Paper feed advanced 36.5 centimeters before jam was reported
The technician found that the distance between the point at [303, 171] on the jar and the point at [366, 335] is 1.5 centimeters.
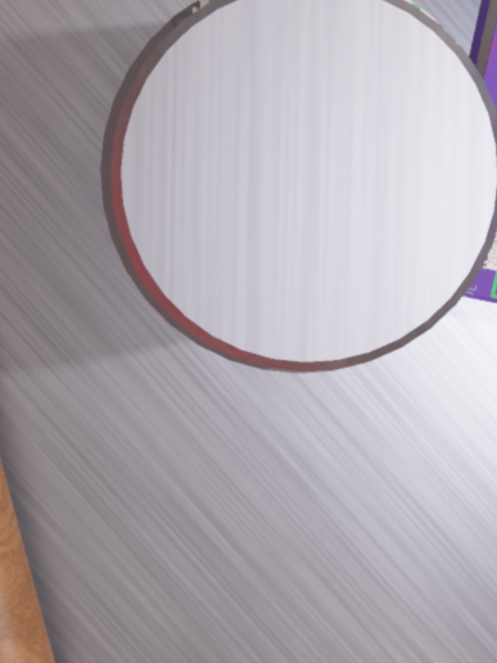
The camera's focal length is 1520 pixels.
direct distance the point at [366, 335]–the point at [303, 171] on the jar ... 1.5 centimeters
